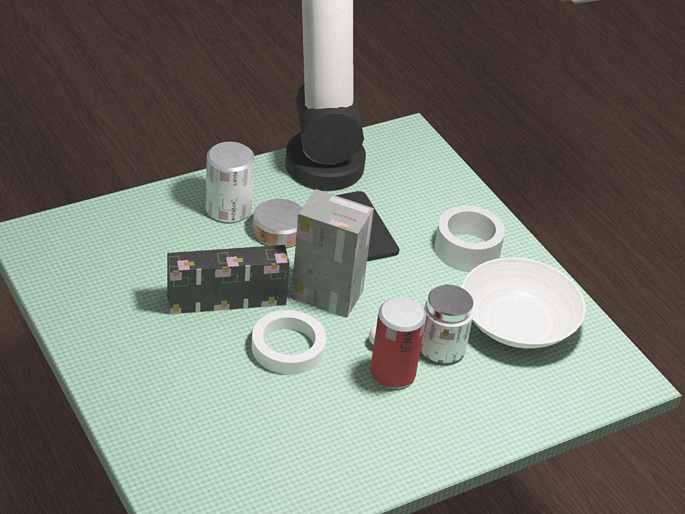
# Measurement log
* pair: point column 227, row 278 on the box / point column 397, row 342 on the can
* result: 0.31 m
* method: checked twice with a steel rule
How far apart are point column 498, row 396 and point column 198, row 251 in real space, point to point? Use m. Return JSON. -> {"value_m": 0.53}
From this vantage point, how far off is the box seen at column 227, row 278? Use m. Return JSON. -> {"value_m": 2.29}
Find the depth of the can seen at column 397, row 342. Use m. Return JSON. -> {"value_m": 2.17}
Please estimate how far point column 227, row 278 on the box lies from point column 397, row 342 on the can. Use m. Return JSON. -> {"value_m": 0.31}
